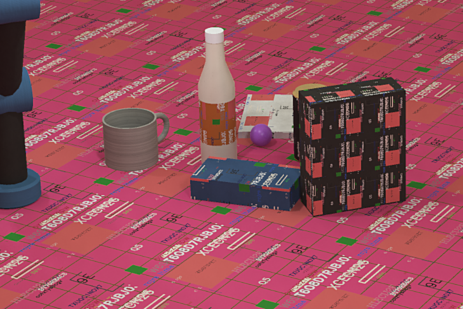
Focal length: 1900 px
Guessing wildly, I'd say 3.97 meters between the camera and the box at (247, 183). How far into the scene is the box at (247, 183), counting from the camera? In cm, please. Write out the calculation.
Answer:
Actual span ≈ 17.5 cm
Endpoints: (191, 176), (299, 189)
Span in pixels = √((299 − 191)² + (189 − 176)²) = 109 px
Depth = focal length × actual span ÷ span in pixels = 1900 × 17.5 ÷ 109 = 305.0 cm
